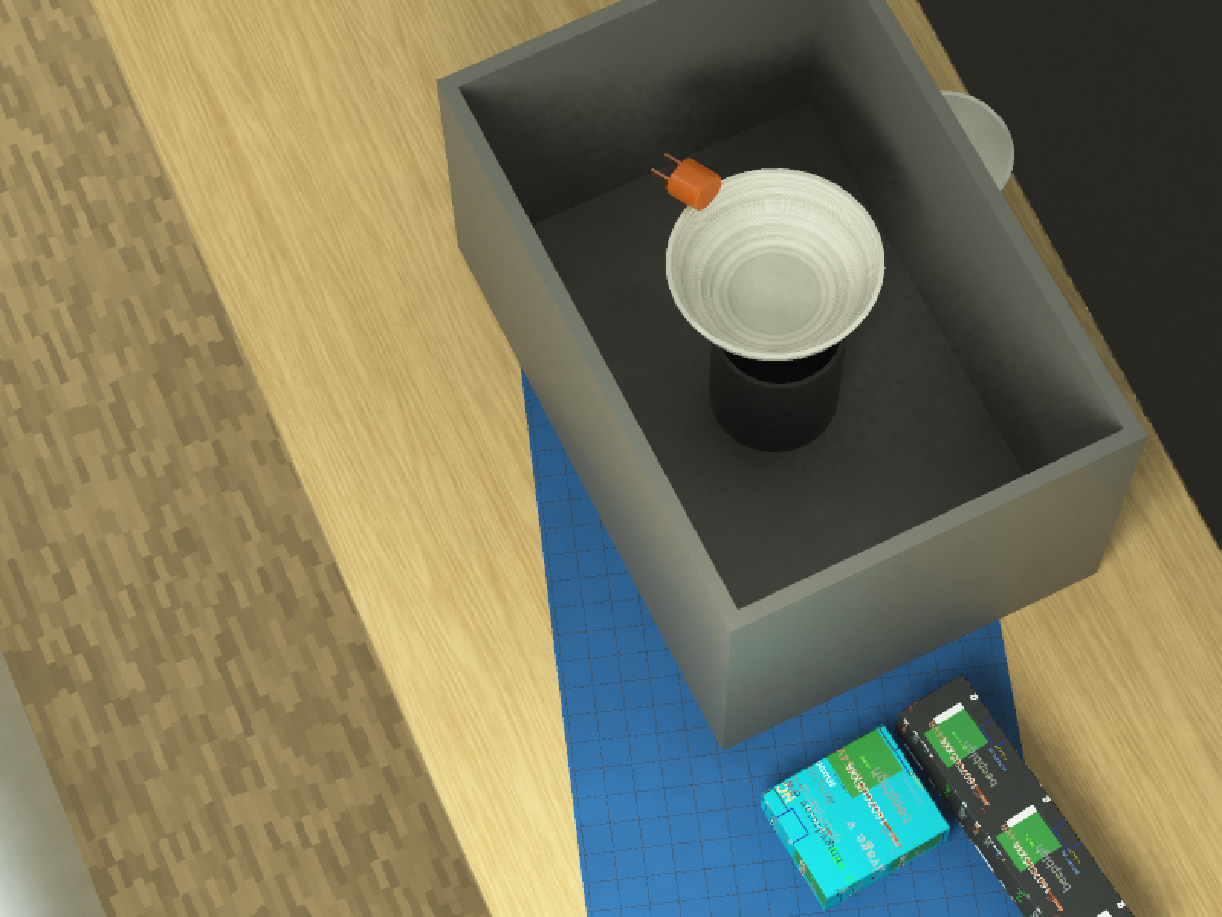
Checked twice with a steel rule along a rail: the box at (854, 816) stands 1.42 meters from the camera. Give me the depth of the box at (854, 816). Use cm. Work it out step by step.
Depth = 142.0 cm, as given
No estimate is needed, so the answer is 142.0 cm.
